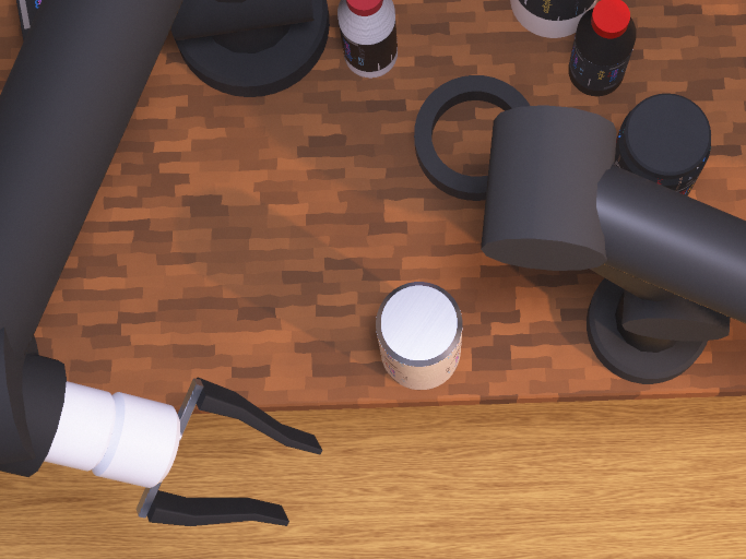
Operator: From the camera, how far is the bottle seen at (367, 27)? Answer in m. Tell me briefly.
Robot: 1.28 m from the camera.
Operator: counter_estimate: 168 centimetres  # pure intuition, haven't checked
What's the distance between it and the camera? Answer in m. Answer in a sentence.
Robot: Its depth is about 1.28 m.
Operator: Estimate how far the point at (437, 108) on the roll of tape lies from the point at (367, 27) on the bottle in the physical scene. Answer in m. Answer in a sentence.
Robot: I get 0.11 m.
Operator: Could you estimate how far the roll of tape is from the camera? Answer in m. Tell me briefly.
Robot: Maybe 1.35 m.
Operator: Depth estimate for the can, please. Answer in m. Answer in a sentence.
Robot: Its depth is about 1.2 m.
